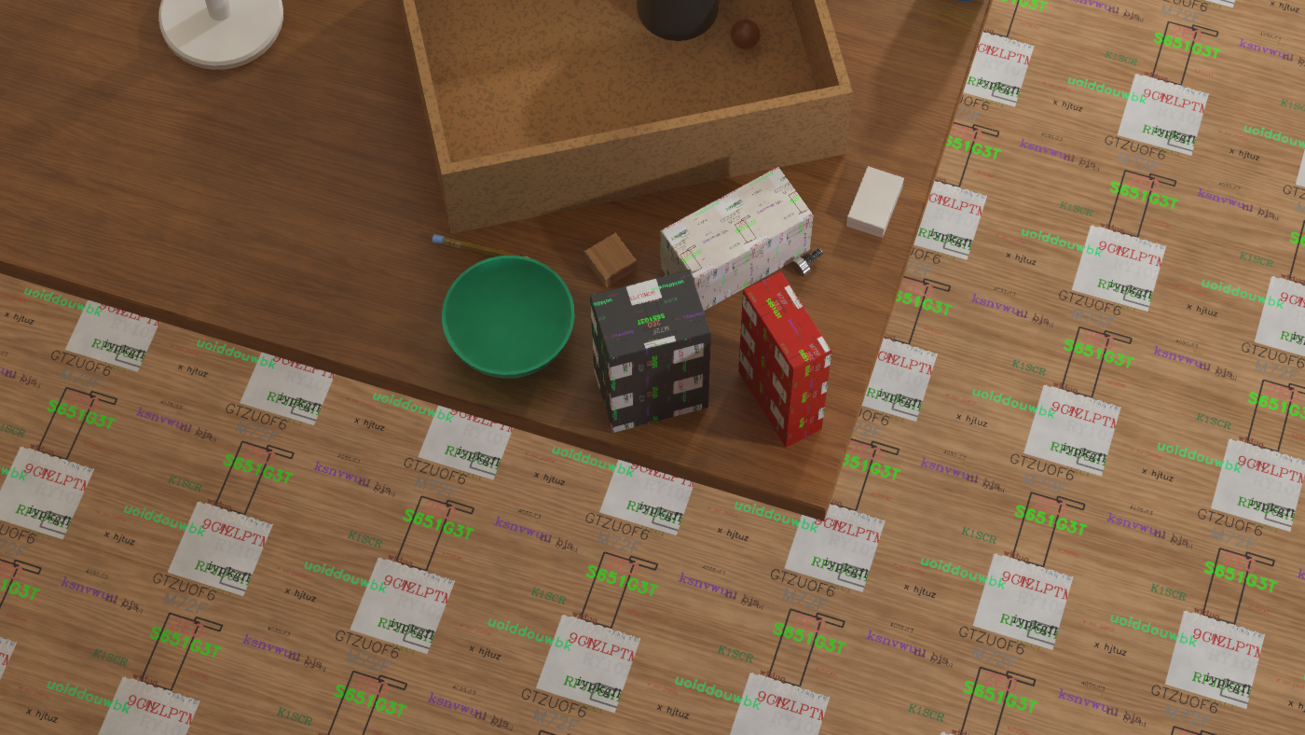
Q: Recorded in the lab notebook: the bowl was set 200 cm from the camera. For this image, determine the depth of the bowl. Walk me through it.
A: Depth ≈ 200.0 cm (from the question)
So the depth is 200.0 cm.
